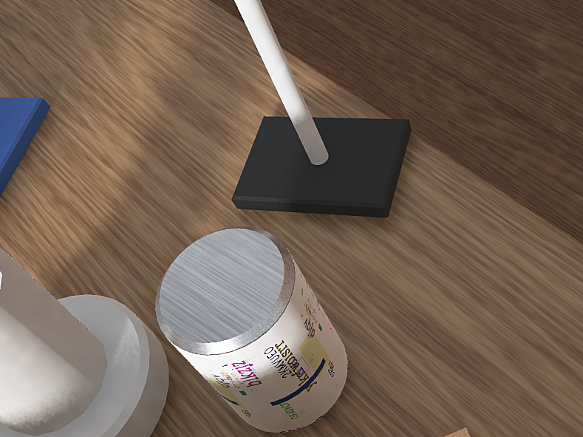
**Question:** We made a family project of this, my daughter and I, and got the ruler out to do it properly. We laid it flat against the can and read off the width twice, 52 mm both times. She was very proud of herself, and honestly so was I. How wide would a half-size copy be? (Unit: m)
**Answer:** 0.026 m.

